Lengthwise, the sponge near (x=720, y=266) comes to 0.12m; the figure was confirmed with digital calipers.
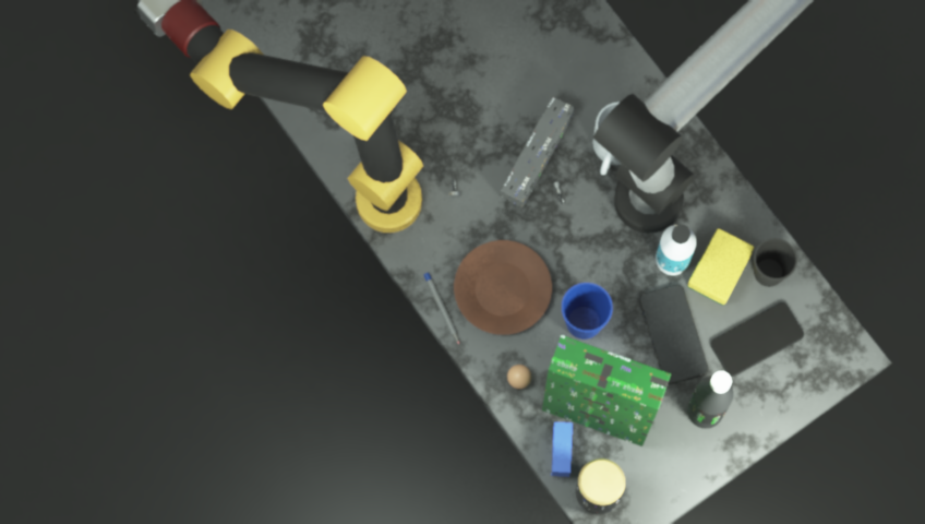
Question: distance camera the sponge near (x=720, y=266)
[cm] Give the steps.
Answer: Physical span ≈ 12.0 cm, as given
Edges: (705, 295), (735, 238)
Span in pixels = √((735 − 705)² + (295 − 238)²) = 64 px
Focal length ≈ 2070 px
Depth = focal length × physical span / span in pixels = 2070 × 12.0 / 64 = 388.1 cm
